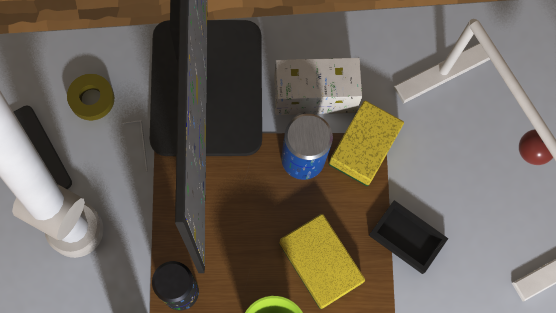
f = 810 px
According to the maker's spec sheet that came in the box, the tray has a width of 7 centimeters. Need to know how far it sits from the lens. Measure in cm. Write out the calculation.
Real size ≈ 7.0 cm (your figure)
Opposite edges: (396, 255), (421, 219)
Size in pixels = √((421 − 396)² + (255 − 219)²) = 44 px
Depth = focal length × real size / size in pixels = 810 × 7.0 / 44 = 128.9 cm
